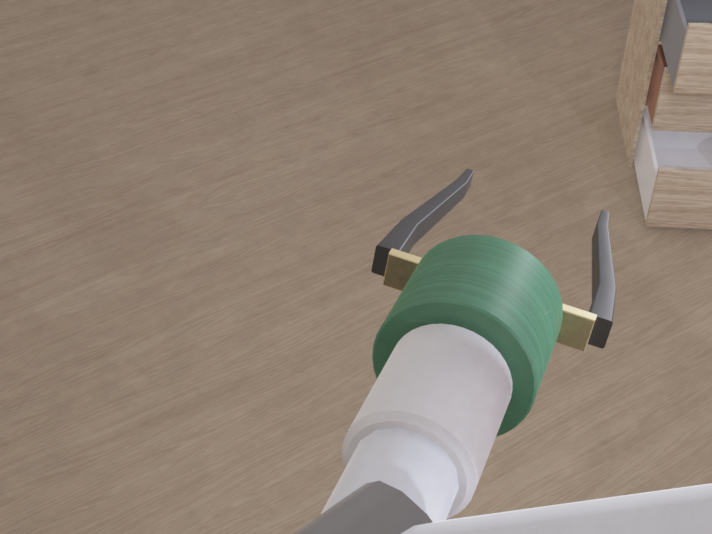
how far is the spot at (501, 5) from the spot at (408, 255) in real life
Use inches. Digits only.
107

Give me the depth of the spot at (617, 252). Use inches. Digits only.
95.5

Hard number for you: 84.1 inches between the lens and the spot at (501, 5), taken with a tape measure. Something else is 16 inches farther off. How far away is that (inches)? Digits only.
100.1

